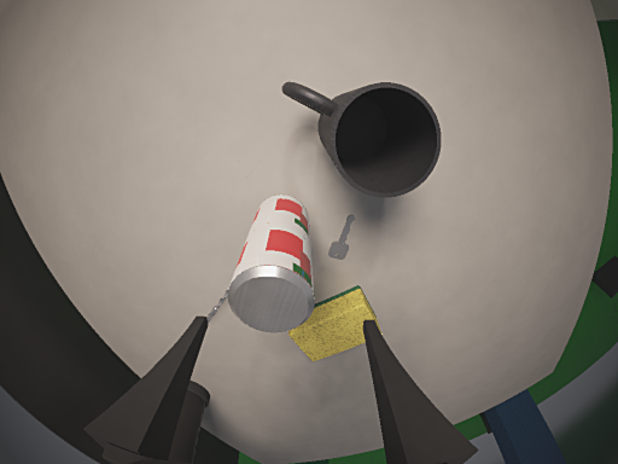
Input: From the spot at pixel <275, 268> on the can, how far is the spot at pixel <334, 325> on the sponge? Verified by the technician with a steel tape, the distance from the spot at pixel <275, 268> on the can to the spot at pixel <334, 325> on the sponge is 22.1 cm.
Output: 22.1 cm.
